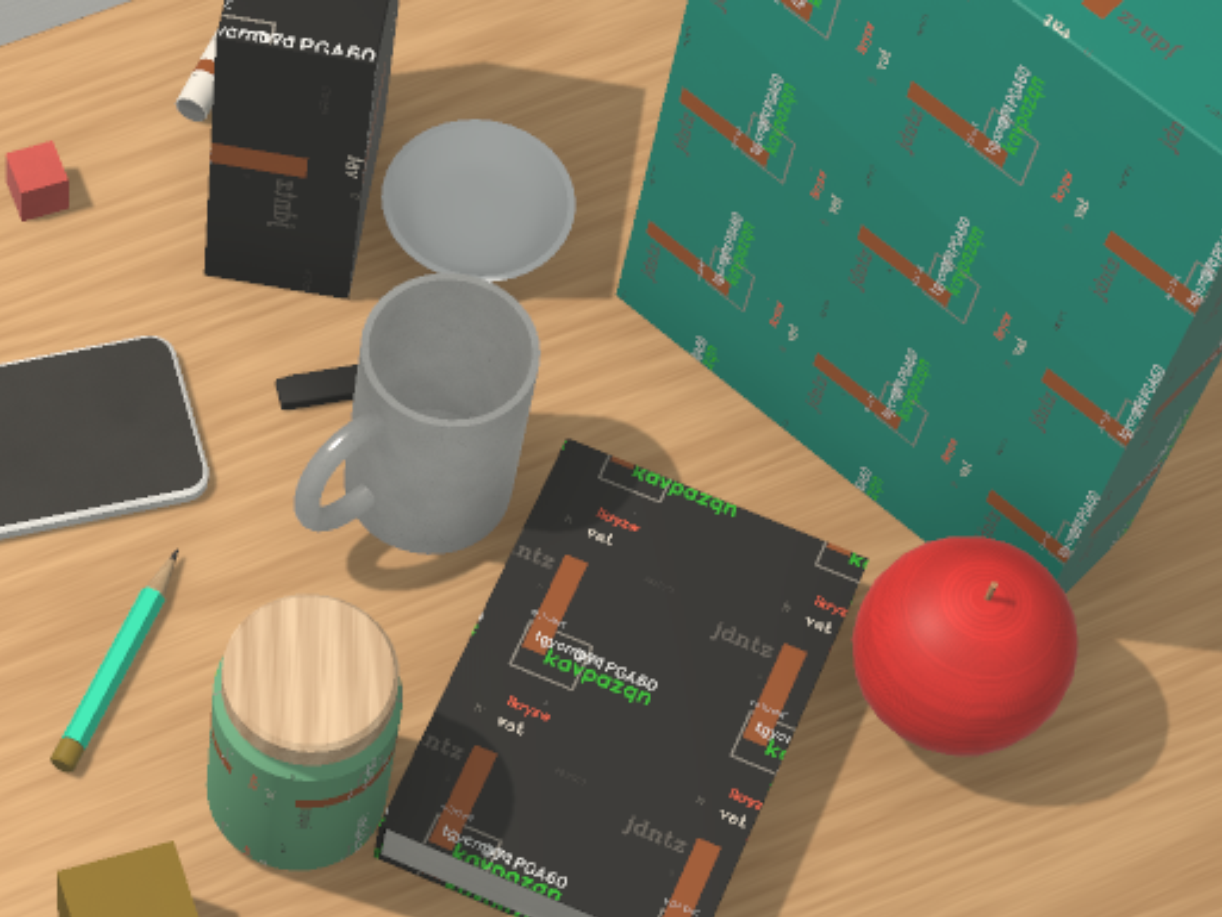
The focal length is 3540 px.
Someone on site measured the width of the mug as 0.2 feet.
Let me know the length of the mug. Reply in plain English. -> It's 0.3 feet long.
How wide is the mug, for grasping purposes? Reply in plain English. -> You said it's 0.2 feet.
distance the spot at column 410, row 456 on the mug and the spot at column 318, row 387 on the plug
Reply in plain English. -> Straight line: 0.3 feet.
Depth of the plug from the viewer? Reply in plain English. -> It's 4.4 feet away.
